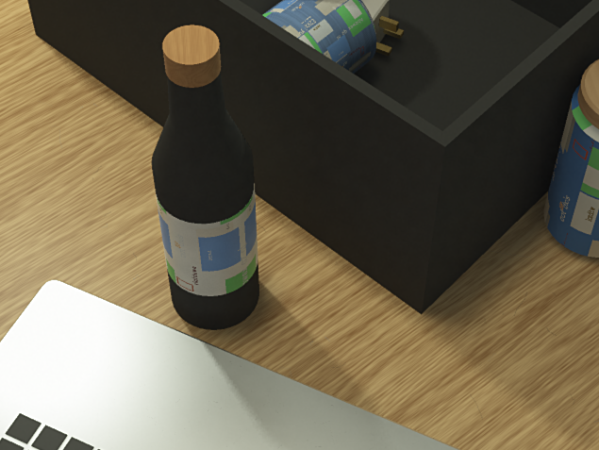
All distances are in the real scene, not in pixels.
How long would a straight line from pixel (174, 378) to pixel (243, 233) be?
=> ~10.7 cm
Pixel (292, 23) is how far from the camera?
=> ~88 cm
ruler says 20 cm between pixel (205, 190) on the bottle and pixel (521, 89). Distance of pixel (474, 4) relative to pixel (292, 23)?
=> ~20 cm
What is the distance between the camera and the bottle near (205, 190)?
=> ~70.6 cm
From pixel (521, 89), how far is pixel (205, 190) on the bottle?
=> 20 cm
